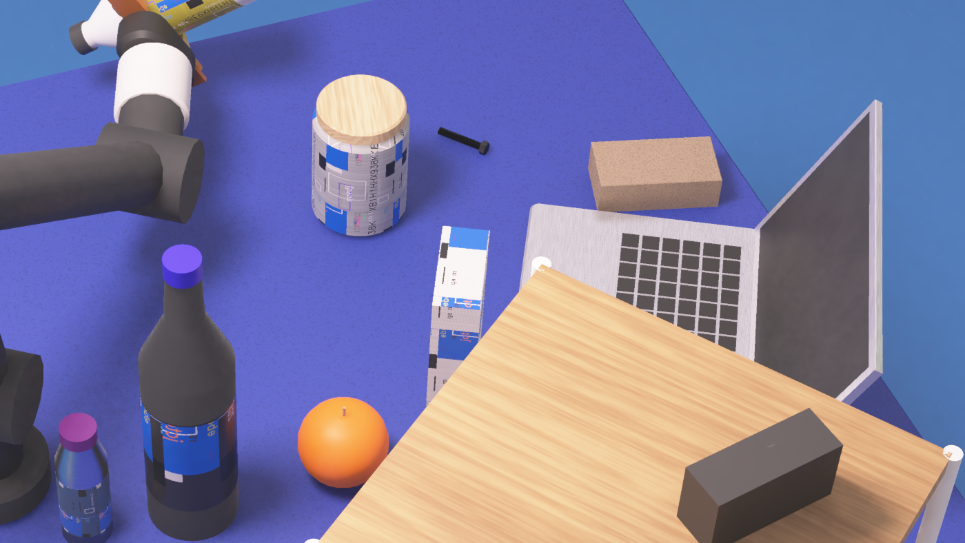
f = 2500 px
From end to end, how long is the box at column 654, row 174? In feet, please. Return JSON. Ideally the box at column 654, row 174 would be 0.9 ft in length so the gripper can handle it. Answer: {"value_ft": 0.4}
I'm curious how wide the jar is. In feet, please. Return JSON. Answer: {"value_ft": 0.3}
